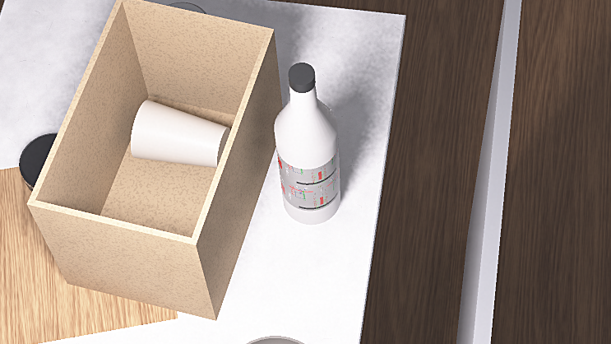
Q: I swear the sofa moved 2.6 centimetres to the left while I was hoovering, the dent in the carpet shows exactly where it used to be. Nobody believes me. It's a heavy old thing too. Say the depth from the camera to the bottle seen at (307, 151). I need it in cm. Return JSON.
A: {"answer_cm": 151}
